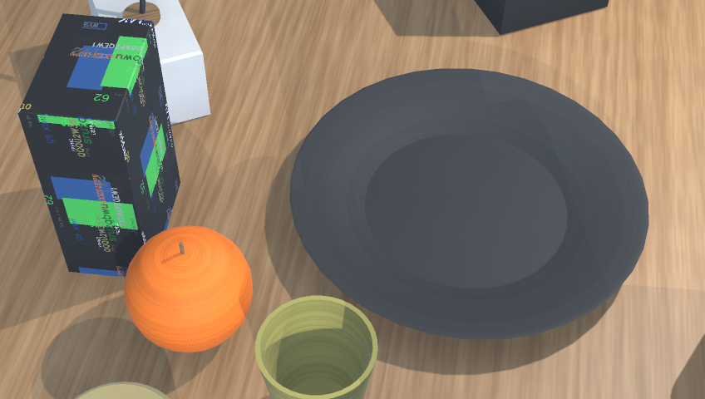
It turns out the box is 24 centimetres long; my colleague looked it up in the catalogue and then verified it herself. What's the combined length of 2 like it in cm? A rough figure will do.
48
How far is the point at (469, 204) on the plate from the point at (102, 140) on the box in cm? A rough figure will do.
37
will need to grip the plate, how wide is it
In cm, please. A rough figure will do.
34
